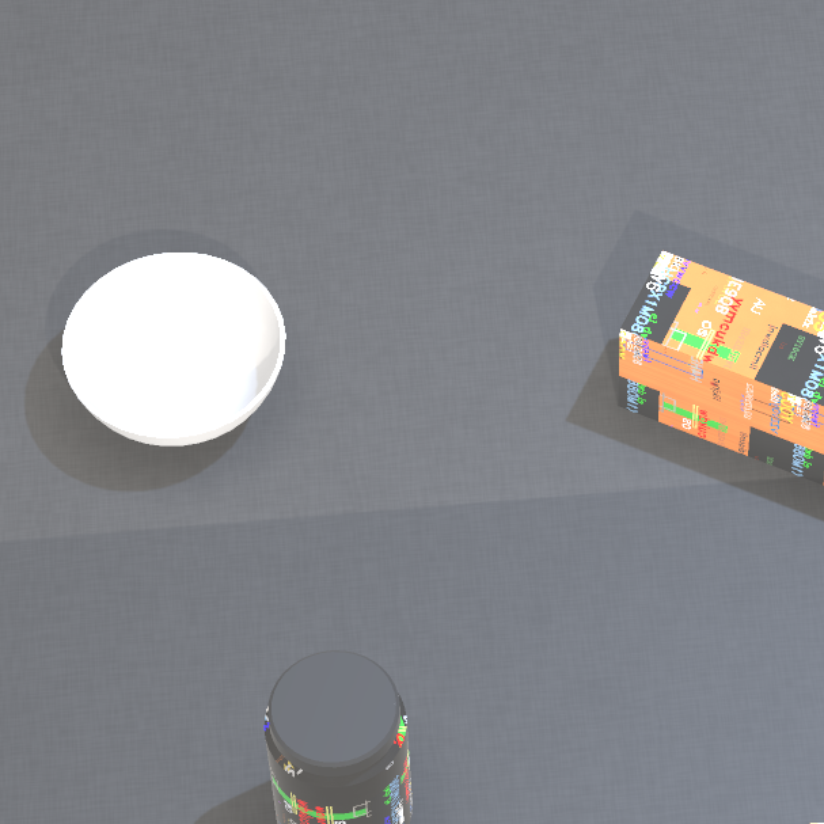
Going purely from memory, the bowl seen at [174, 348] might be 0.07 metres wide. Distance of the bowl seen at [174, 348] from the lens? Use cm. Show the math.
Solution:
Actual size ≈ 13.4 cm
Opposite edges: (63, 349), (284, 349)
Size in pixels = 284 − 63 = 221 px
Focal length ≈ 3740 px
Depth = focal length × actual size ÷ size in pixels = 3740 × 13.4 ÷ 221 = 226.8 cm
